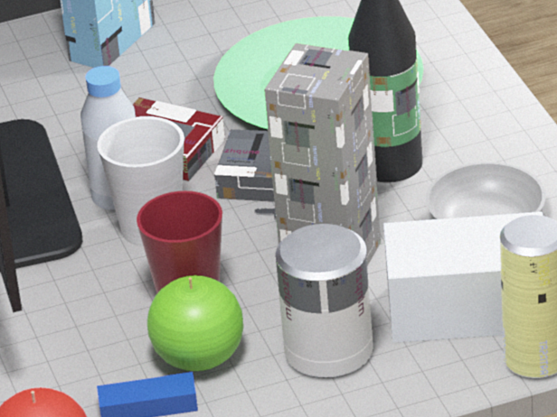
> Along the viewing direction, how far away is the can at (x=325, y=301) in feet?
7.7 ft.
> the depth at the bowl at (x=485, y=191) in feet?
8.5 ft.
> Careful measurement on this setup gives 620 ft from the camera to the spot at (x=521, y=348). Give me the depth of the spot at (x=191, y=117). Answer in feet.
8.8 ft.
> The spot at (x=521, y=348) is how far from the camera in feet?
Roughly 7.8 ft. The 620 ft figure must have the wrong number or unit.
